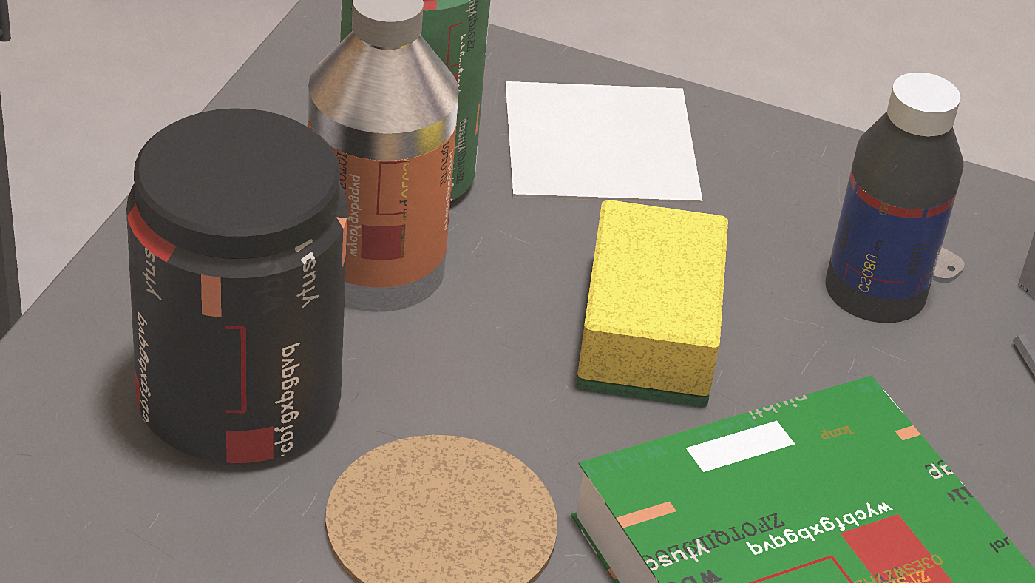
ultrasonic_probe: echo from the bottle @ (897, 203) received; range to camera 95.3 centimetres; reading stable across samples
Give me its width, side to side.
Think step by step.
Distance from the camera ≈ 95.3 cm (from the question)
Edge pixels: (848, 183), (951, 211)
Size in the image = √((951 - 848)² + (211 - 183)²) = 107 px
Focal length ≈ 2100 px
Actual size = distance from the camera · size in the image / focal length = 95.3 · 107 / 2100 = 4.9 cm
